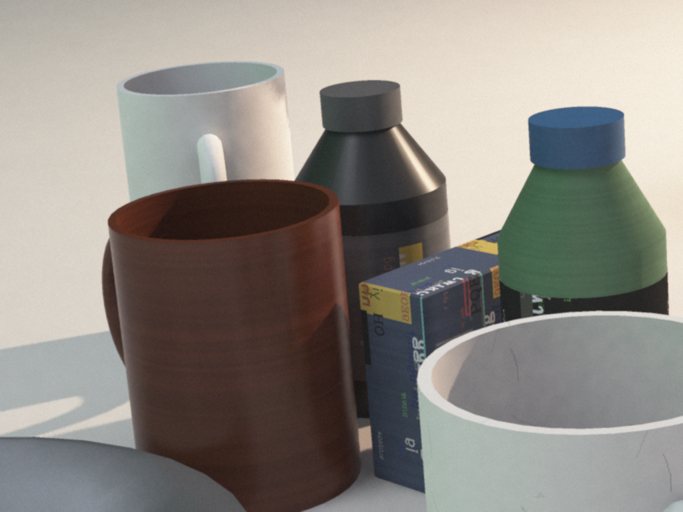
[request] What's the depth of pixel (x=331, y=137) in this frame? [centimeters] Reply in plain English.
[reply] The range from the camera to pixel (x=331, y=137) is 66.3 centimetres.
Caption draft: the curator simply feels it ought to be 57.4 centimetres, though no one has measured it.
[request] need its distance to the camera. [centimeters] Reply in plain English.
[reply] The distance from the camera to pixel (x=331, y=137) is 66.3 centimetres.
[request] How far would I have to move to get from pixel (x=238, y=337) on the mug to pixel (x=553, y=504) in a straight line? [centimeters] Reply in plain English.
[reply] The segment joining pixel (x=238, y=337) on the mug and pixel (x=553, y=504) has a length of 23 centimetres.
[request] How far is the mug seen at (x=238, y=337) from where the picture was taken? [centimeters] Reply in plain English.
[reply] Relative to the camera, the mug seen at (x=238, y=337) sits at a depth of 57.7 centimetres.
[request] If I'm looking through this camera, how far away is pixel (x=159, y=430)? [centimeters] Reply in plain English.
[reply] Pixel (x=159, y=430) is at a depth of 59.7 centimetres.
